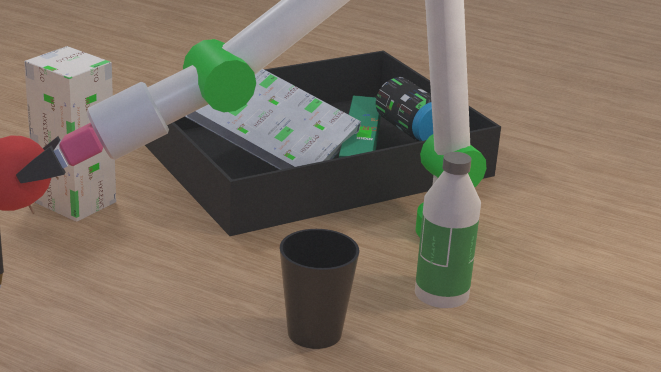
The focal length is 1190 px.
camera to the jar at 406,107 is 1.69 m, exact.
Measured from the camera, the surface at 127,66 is 2.01 m away.
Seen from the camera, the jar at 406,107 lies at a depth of 1.69 m.
